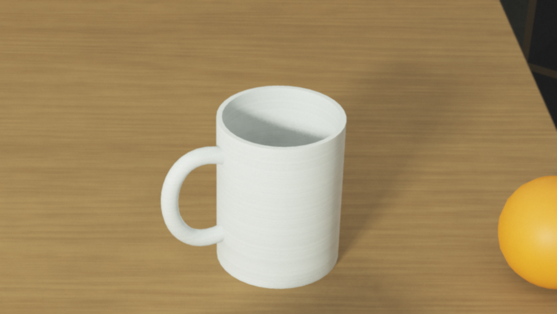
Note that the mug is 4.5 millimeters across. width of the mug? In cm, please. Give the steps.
4.5 millimeters can't be right, so I'll go by the picture.
Distance ≈ 69.2 cm
Endpoints: (165, 180), (341, 191)
Size in the image = √((341 − 165)² + (191 − 180)²) = 176 px
Focal length ≈ 1190 px
Actual size = distance × size in the image / focal length = 69.2 × 176 / 1190 = 10.2 cm
